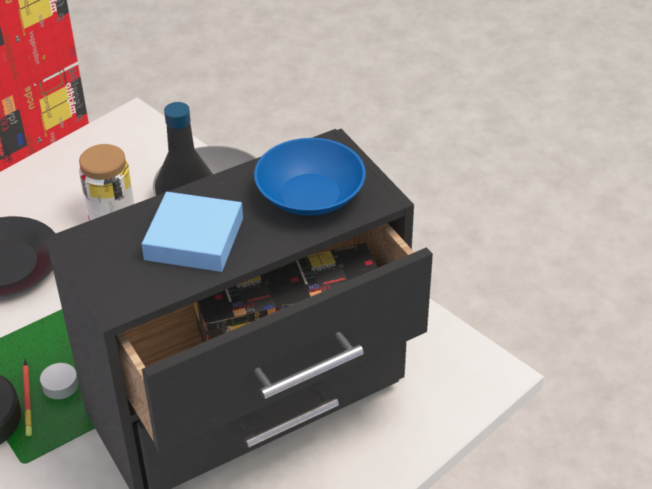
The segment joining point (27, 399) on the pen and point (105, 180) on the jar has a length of 33 cm.
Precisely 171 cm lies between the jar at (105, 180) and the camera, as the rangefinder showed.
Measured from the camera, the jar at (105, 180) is 171 cm away.
